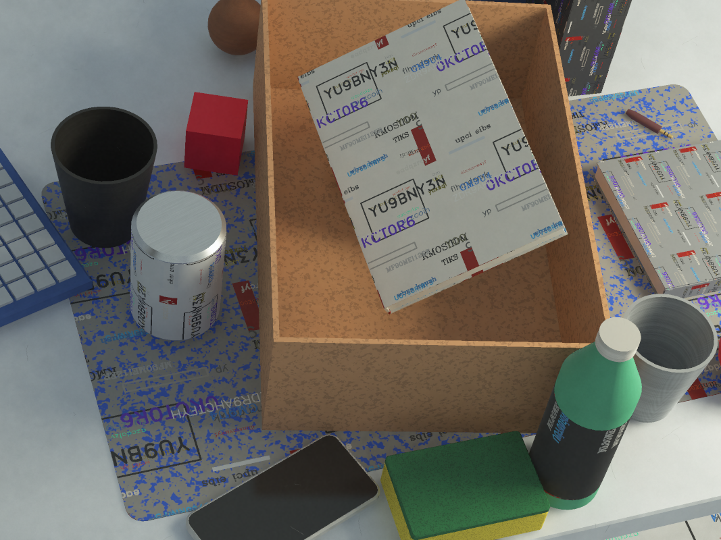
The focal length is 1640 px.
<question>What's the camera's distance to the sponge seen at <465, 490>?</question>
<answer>1246mm</answer>
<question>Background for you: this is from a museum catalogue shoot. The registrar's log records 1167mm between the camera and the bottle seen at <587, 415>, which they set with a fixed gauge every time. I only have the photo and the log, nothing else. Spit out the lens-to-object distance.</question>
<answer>1167mm</answer>
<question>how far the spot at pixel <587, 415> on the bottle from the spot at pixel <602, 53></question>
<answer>465mm</answer>
